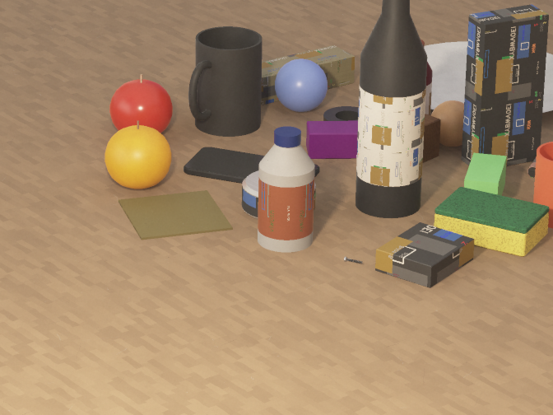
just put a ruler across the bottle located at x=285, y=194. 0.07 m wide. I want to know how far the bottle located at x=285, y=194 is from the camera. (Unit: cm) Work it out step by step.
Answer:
True span ~ 7.0 cm (from the question)
Edge pixels: (258, 188), (313, 190)
Apparent span = sqrt((313 - 258)**2 + (190 - 188)**2) = 55 px
Focal length ~ 2600 px
Distance from the camera = focal length * true span / apparent span = 2600 * 7.0 / 55 = 330.9 cm
